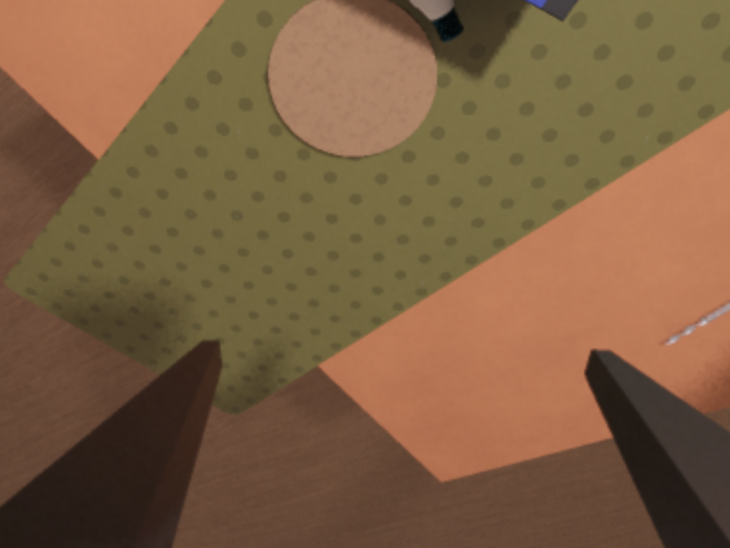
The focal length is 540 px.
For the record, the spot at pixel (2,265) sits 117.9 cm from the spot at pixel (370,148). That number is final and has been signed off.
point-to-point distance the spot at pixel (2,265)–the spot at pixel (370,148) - 117.9 cm.
